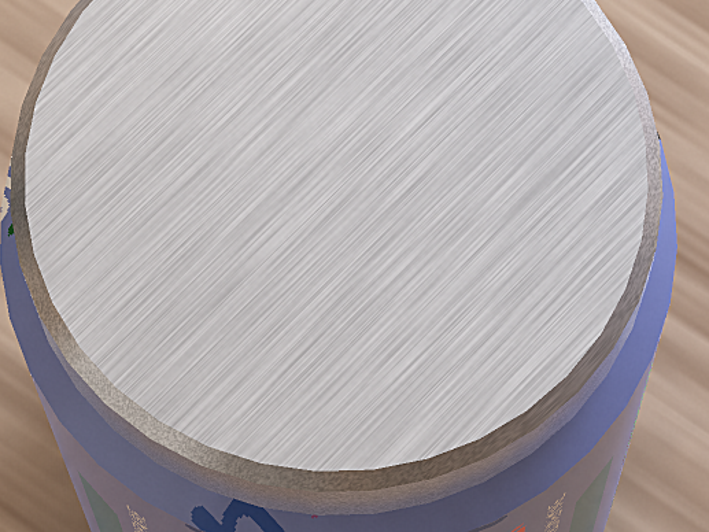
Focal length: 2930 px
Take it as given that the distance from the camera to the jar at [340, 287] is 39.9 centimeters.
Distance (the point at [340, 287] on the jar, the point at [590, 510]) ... 8.3 centimeters
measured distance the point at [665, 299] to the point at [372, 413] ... 5.3 centimeters
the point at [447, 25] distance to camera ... 41.2 centimeters
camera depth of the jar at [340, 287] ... 39.9 centimeters
